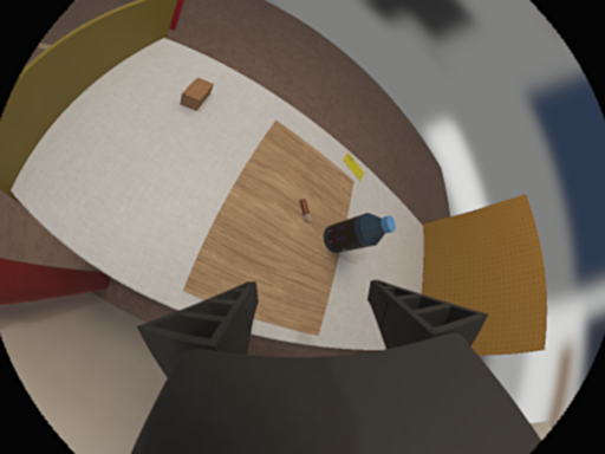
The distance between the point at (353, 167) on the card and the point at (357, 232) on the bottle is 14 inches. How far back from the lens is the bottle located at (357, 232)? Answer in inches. about 17.1 inches
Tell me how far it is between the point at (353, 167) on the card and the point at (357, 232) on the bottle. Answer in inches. 14 inches
